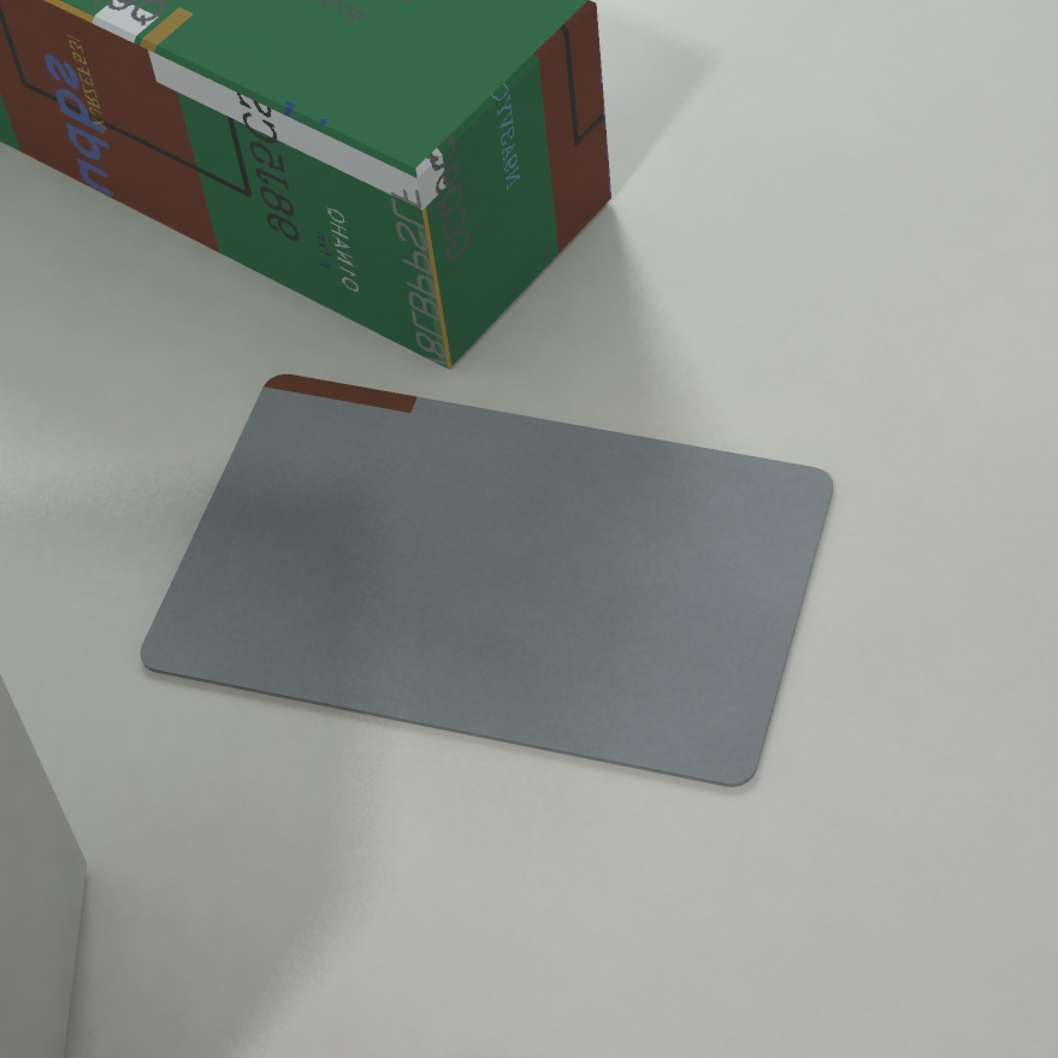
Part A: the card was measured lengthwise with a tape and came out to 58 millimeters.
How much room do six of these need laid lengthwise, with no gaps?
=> 348 millimeters.
